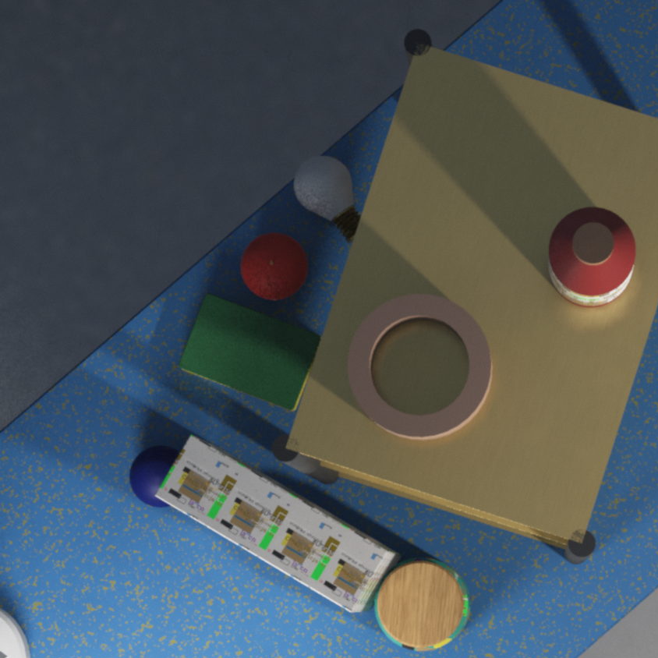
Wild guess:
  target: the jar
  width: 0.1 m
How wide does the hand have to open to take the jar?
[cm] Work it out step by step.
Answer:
Depth ≈ 307.5 cm
Opposite edges: (388, 637), (455, 570)
Span in pixels = √((455 − 388)² + (637 − 570)²) = 95 px
Focal length ≈ 3510 px
Real span = depth × span in pixels / focal length = 307.5 × 95 / 3510 = 8.3 cm
